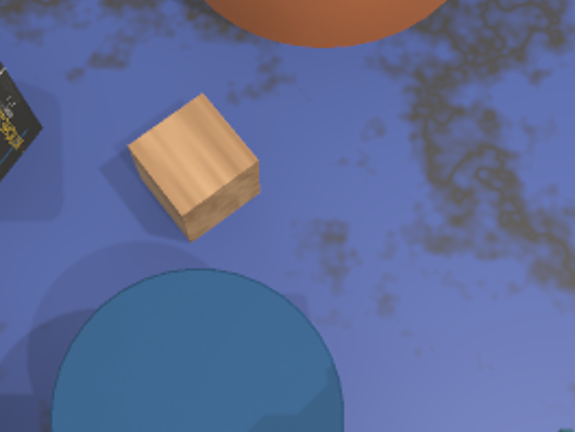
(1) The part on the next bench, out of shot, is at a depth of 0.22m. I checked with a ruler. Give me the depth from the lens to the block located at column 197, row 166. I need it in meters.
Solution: 0.206m
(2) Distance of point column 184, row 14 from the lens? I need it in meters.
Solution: 0.248m
